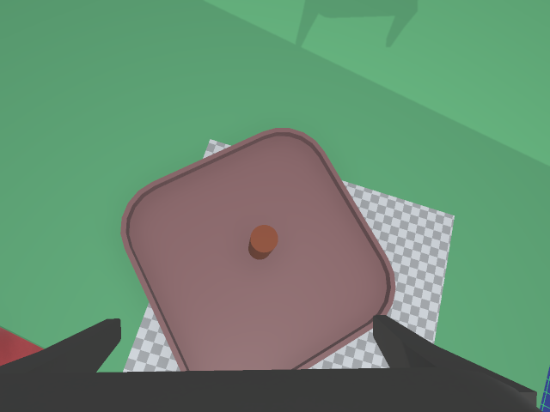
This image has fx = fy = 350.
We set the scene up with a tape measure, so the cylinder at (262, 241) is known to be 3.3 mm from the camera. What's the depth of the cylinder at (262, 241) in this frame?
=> I think there's been a mix-up: it looks like 345 mm, not 3.3 mm.
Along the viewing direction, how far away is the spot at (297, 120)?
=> Depth: 477 mm.
